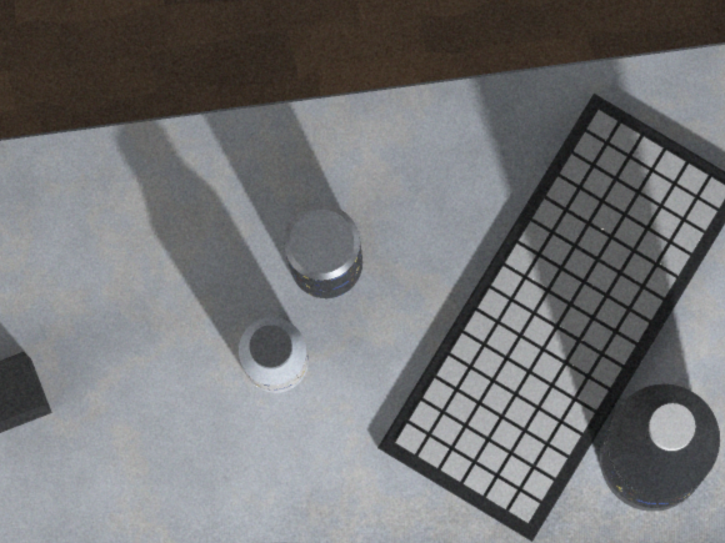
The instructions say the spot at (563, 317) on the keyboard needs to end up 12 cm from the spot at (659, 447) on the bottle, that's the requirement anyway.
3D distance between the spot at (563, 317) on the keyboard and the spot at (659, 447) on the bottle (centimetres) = 29
